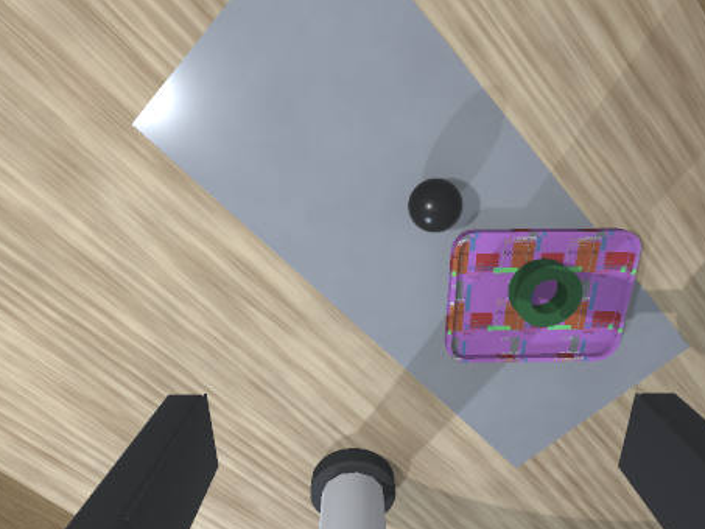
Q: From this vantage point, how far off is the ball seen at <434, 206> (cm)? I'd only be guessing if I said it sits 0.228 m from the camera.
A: Roughly 30.4 cm from the viewpoint.
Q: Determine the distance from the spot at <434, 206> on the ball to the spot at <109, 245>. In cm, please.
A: 27.5 cm
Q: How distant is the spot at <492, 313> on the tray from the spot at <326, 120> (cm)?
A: I get 22.3 cm.
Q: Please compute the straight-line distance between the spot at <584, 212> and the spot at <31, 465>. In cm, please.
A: That's roughly 59.9 cm.
